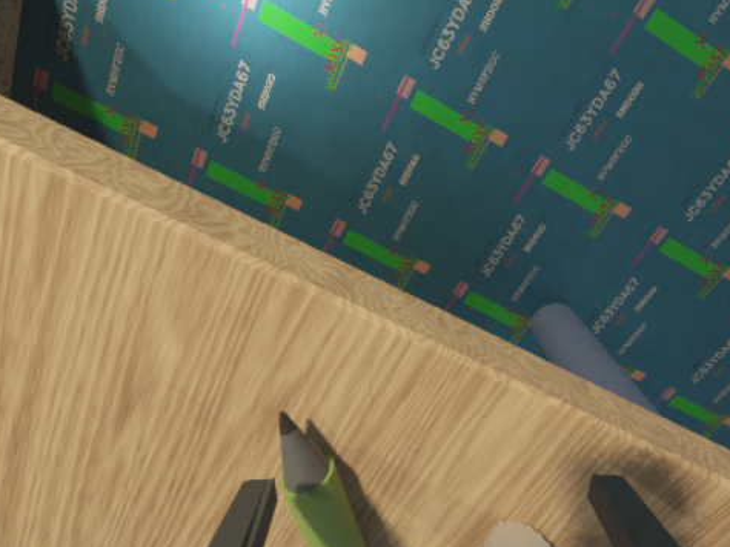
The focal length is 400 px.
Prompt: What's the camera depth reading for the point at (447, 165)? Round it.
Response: It's roughly 69 cm from the lens.

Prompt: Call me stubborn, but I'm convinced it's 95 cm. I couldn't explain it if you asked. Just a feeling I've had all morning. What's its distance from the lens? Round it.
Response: Approximately 69 cm.

